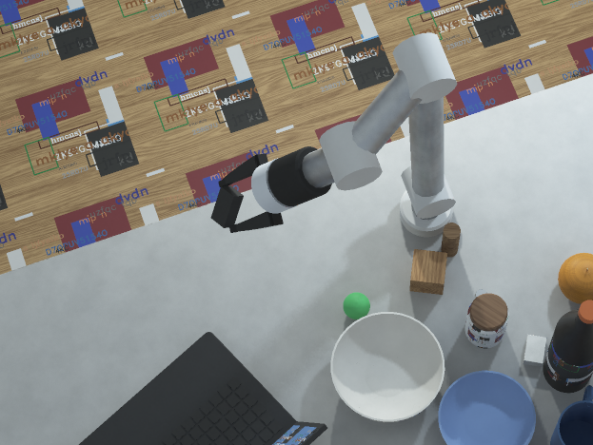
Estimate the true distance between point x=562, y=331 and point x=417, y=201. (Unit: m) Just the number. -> 0.32
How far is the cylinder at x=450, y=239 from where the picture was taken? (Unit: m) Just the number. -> 2.82
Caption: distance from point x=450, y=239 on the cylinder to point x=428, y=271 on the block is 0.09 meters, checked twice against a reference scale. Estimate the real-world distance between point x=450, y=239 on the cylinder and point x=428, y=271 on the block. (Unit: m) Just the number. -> 0.09
